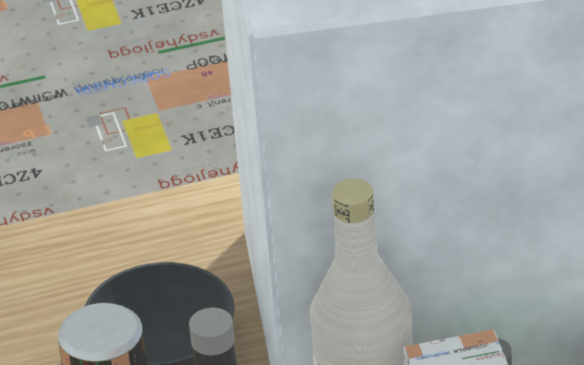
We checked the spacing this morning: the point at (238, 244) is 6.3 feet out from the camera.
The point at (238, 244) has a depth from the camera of 6.3 feet.
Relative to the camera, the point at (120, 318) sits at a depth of 5.7 feet.
